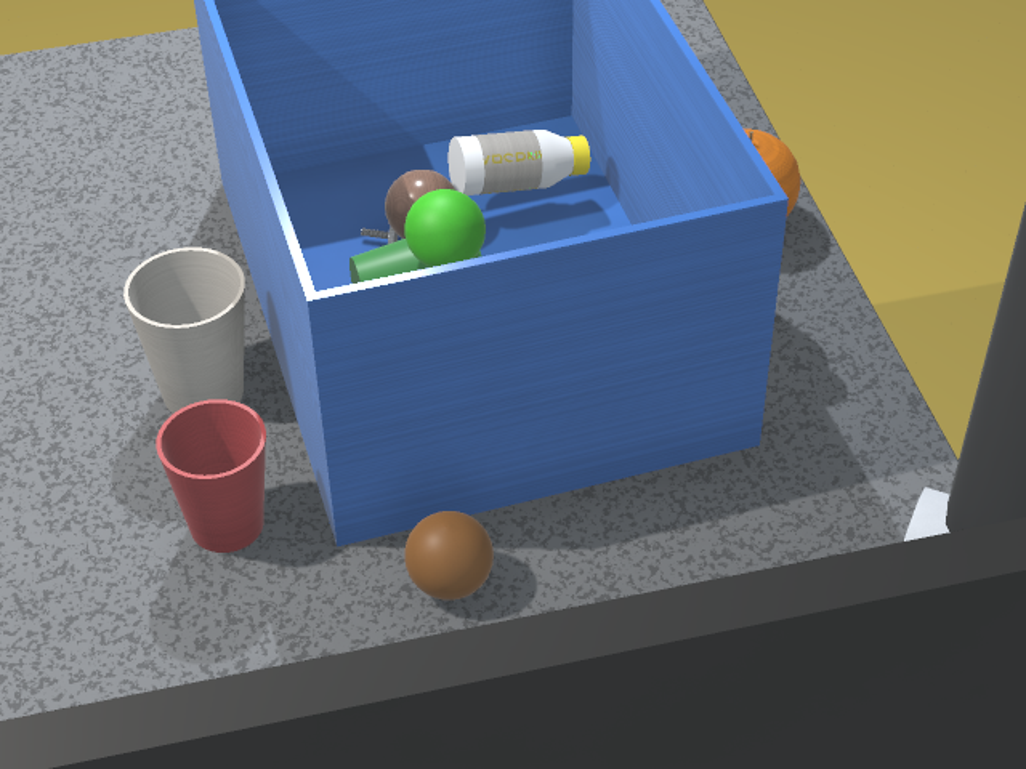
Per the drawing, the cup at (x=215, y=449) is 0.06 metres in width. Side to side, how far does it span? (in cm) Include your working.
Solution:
Physical size ≈ 6.0 cm, as given
No estimate is needed, so the answer is 6.0 cm.
